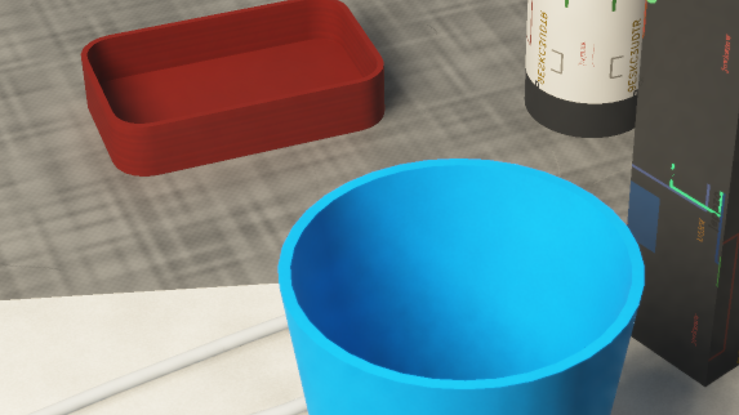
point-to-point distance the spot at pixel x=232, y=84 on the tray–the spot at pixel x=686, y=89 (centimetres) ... 22.9
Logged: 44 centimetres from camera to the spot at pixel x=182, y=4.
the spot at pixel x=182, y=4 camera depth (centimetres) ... 44
